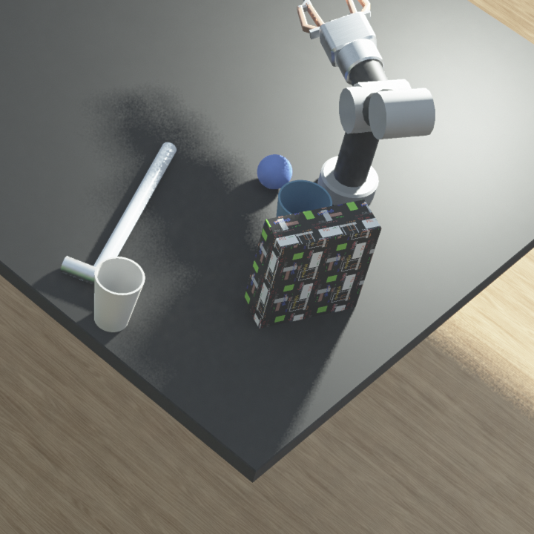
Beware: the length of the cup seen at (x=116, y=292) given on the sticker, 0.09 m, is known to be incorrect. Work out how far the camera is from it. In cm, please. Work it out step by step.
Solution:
Actual size ≈ 11.3 cm
Edge pixels: (119, 256), (119, 331)
Apparent size = 331 − 256 = 75 px
Focal length ≈ 2110 px
Distance = focal length × actual size / apparent size = 2110 × 11.3 / 75 = 317.9 cm
